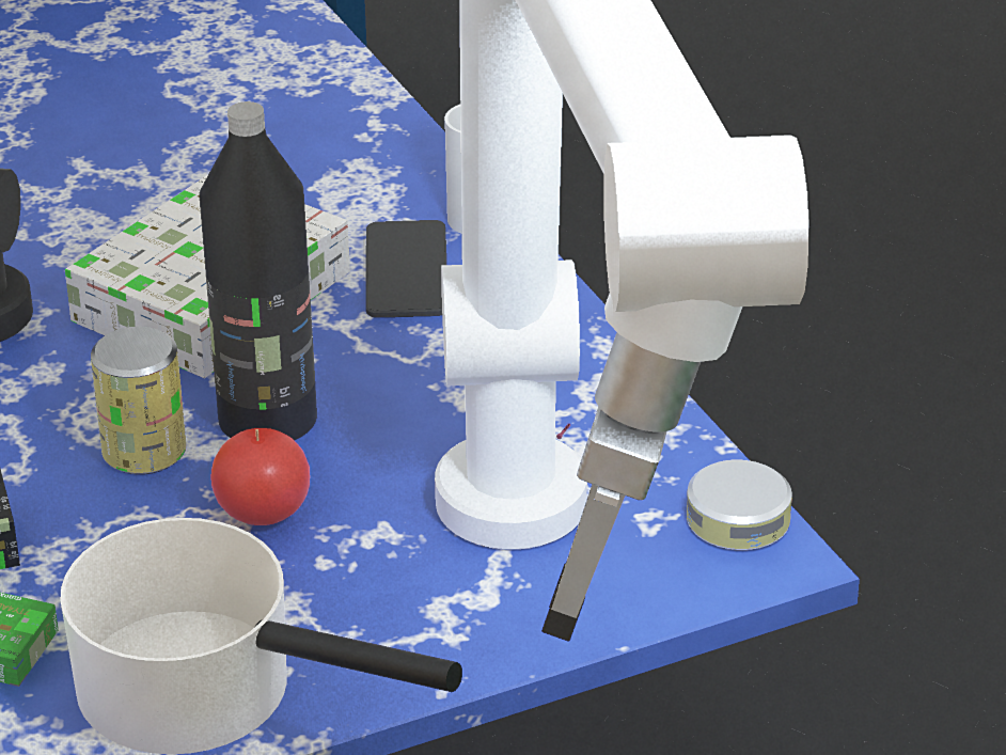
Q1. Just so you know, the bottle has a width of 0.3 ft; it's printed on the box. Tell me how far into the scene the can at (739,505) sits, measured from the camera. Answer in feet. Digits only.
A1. 7.7

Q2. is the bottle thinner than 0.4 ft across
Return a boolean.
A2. True

